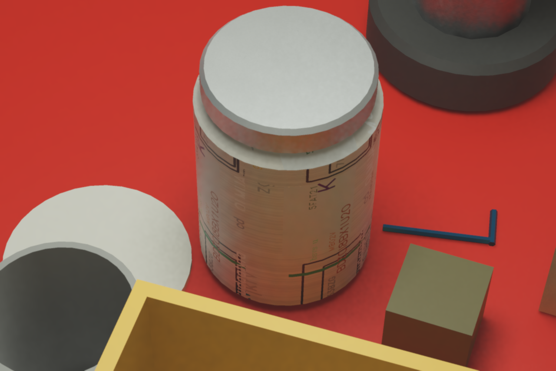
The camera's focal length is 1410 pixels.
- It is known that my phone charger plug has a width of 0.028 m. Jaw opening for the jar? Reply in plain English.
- Around 0.08 m across.
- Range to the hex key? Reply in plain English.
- The depth is 0.693 m.
